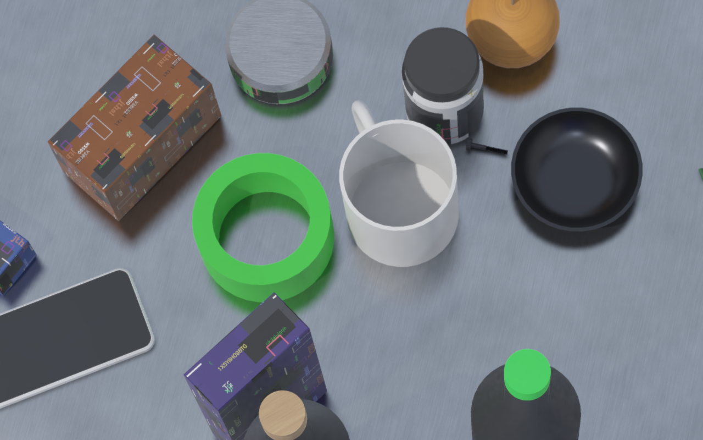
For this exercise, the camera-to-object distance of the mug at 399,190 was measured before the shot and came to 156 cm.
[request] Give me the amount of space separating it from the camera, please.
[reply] 156 cm.
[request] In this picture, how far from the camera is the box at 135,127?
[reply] Around 152 cm.
